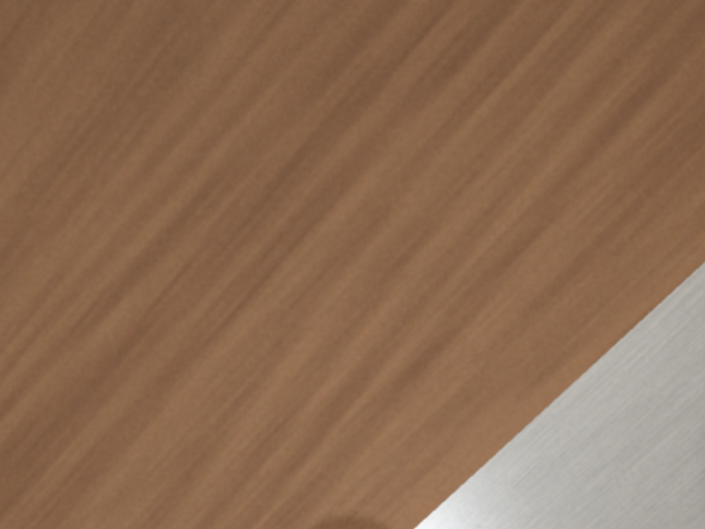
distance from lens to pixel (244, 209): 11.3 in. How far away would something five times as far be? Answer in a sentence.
That comes to 56.5 in.

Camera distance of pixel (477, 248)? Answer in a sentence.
It's 11.6 in away.

